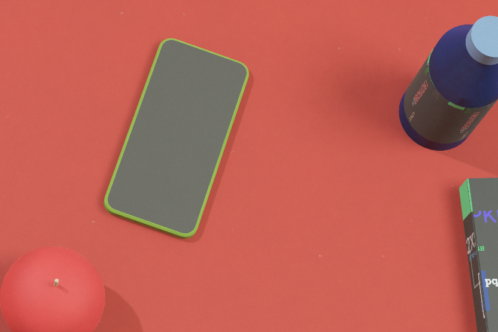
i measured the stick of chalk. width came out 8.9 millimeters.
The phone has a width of 69 millimeters.
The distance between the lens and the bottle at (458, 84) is 1188 millimeters.
